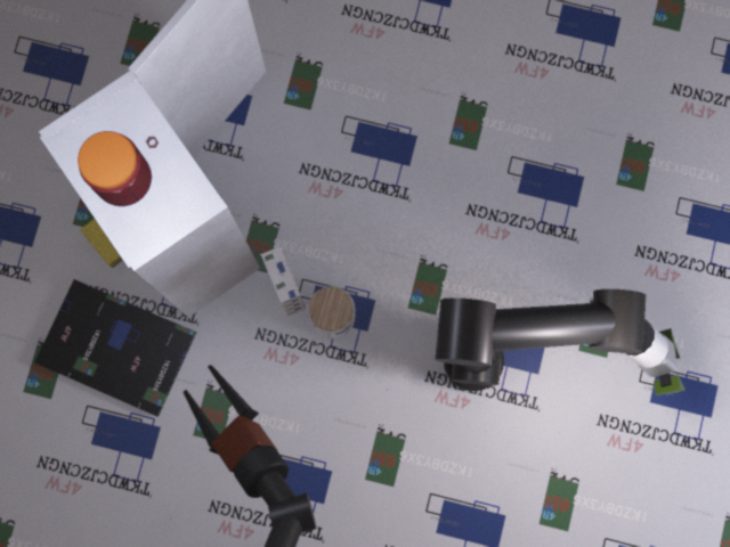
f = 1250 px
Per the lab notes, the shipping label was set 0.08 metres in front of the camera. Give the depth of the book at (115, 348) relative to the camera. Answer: Approx. 2.3 metres.
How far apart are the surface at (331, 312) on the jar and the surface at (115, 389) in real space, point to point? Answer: Approx. 0.43 metres.
